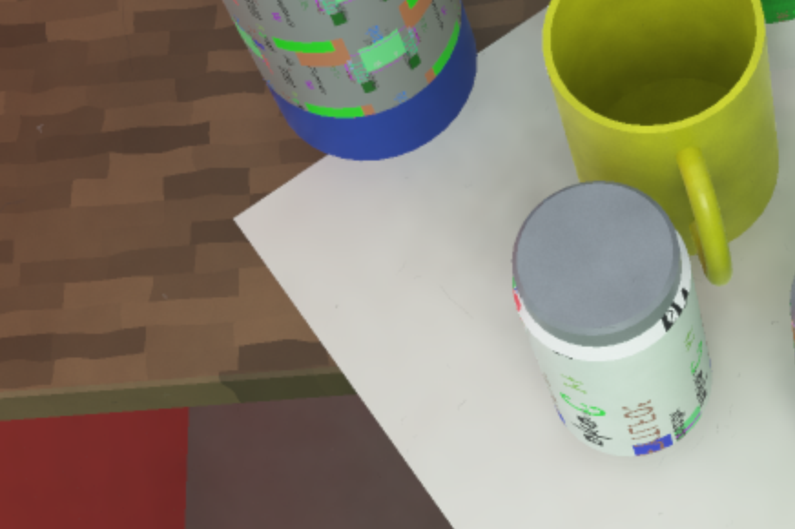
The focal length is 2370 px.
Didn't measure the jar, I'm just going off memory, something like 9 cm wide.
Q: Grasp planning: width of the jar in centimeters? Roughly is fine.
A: Looks like 6 cm.
